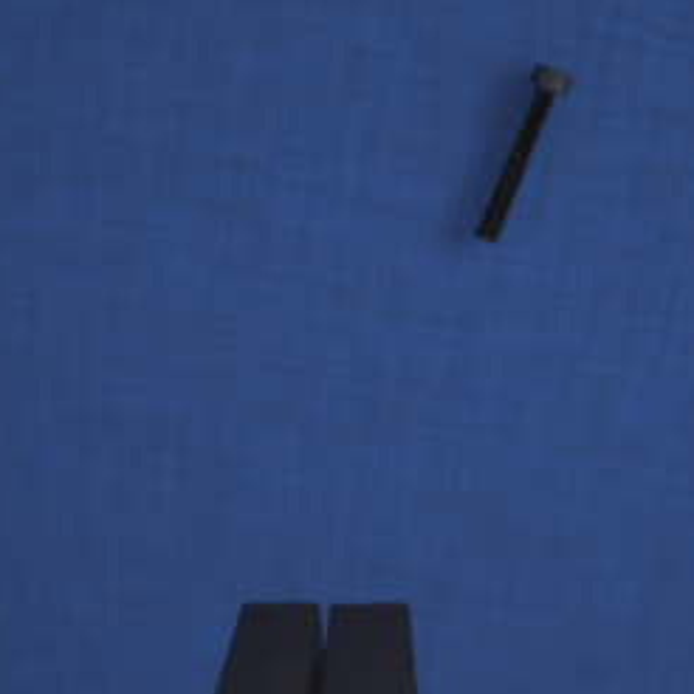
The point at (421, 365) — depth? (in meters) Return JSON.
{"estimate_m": 0.203}
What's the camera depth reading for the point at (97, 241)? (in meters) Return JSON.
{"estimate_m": 0.196}
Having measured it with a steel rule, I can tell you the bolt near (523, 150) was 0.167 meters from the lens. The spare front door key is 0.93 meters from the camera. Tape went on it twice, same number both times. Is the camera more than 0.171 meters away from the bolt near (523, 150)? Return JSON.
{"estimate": false}
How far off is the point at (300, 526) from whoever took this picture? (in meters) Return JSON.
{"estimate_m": 0.213}
